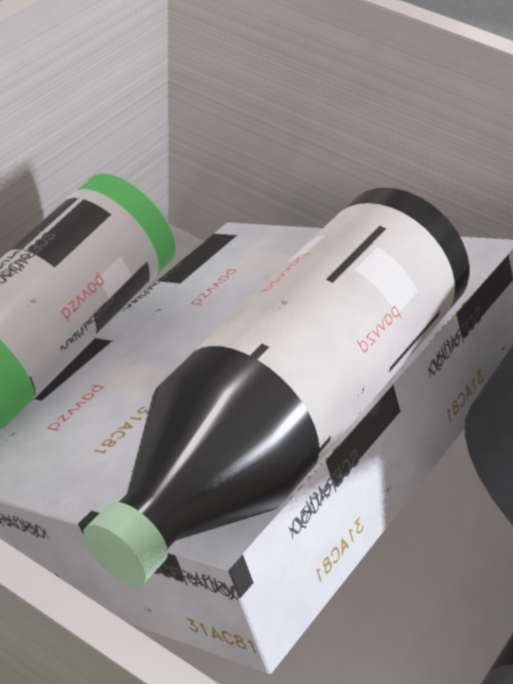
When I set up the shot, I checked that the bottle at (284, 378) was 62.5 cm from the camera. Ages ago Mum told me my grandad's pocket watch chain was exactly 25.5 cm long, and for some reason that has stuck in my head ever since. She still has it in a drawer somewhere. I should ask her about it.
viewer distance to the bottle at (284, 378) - 62.5 cm
